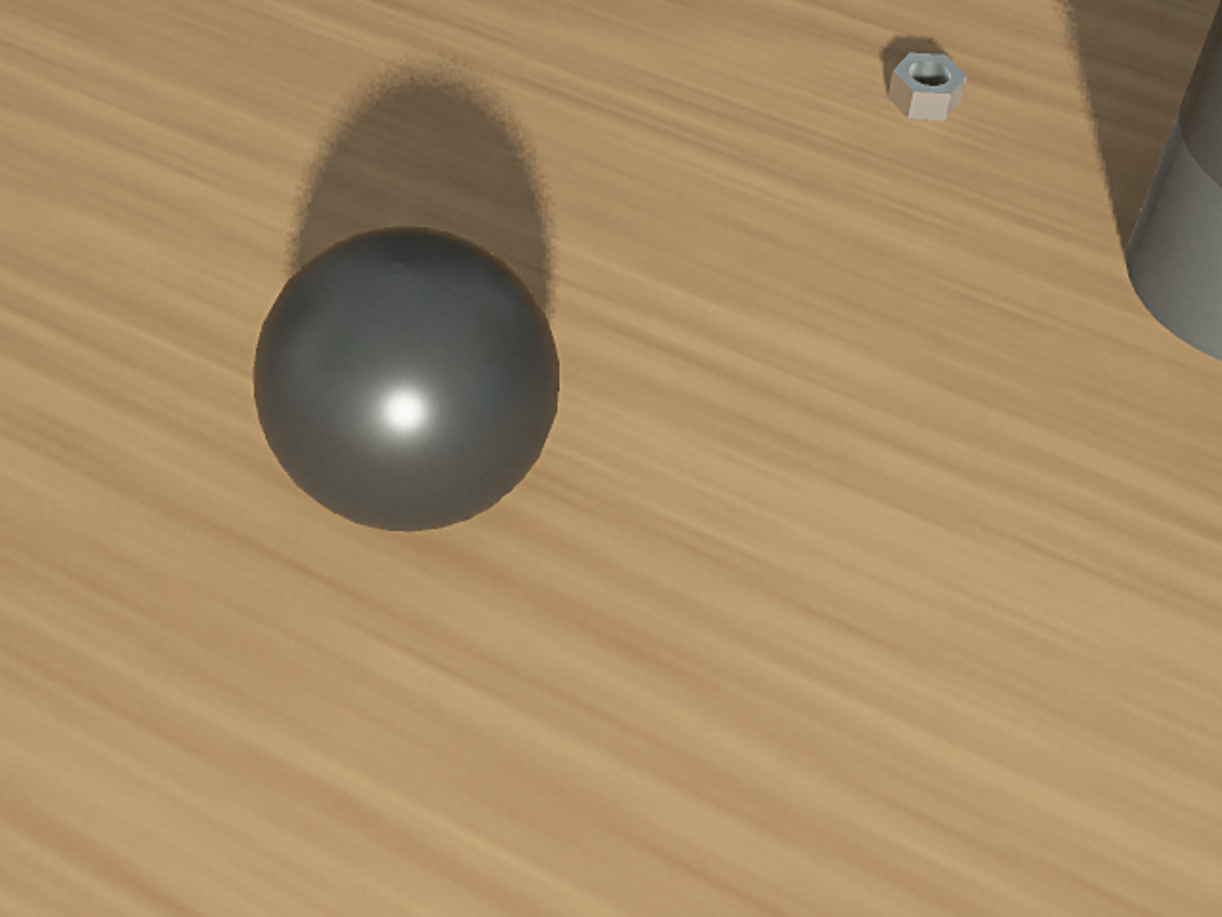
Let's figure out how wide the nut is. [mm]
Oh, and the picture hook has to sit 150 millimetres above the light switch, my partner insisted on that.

Roughly 17 millimetres.

